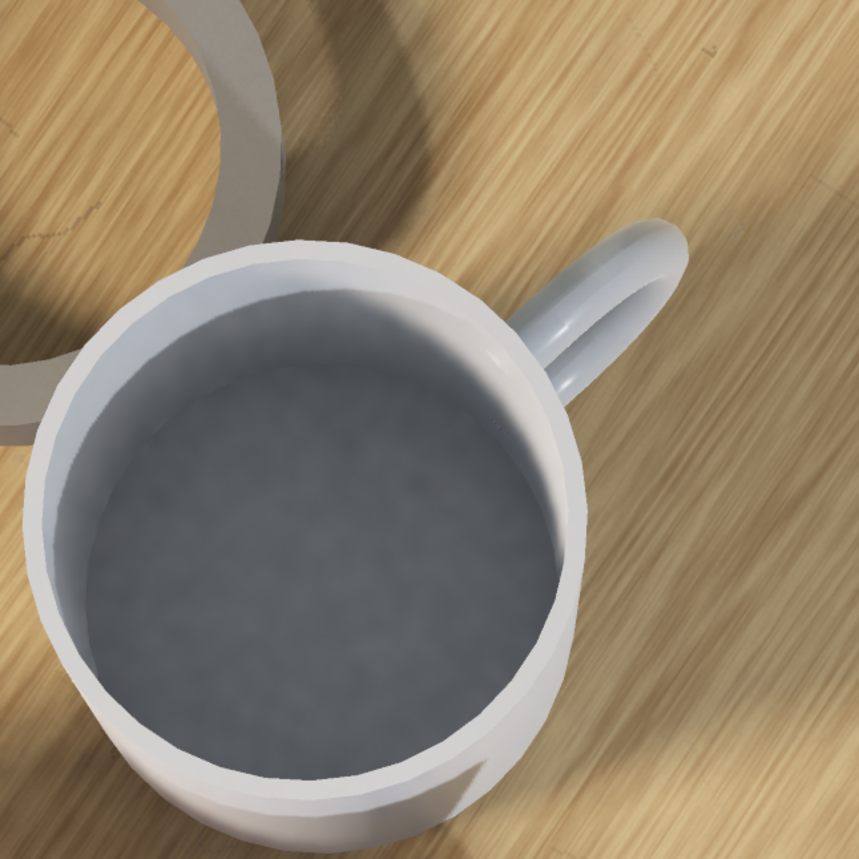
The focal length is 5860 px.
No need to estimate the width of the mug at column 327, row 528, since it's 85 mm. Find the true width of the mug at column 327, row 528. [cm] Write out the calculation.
Physical span ≈ 8.5 cm, as given
No estimate is needed, so the answer is 8.5 cm.
